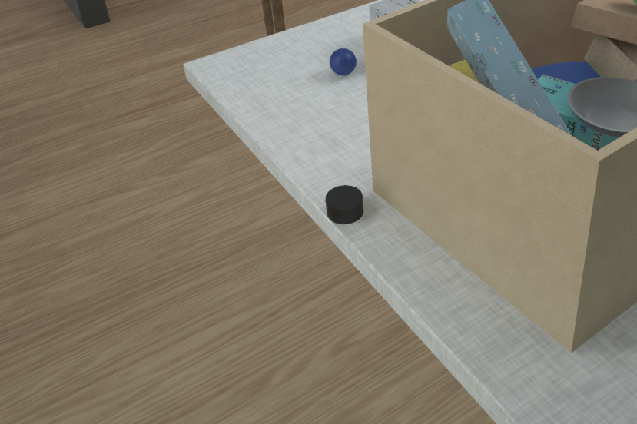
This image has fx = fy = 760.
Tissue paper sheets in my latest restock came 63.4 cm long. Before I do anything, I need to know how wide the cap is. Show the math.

Distance from the camera: about 83.7 cm
Edges: (326, 204), (363, 204)
Size in pixels = 363 - 326 = 37 px
Real size = distance from the camera * size in pixels / focal length = 83.7 * 37 / 760 = 4.1 cm
